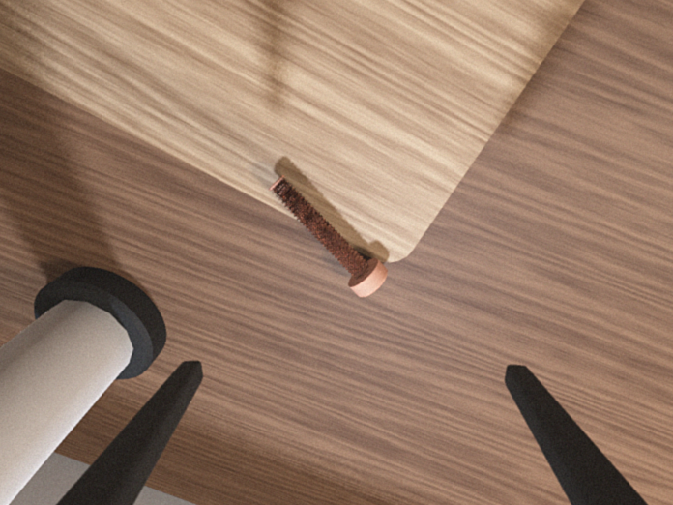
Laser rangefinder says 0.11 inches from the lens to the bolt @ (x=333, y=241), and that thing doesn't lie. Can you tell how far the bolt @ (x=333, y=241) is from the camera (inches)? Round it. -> About 9 inches, going by the photo. Is 0.11 inches a typo?
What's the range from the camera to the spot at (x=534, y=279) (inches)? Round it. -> 9 inches
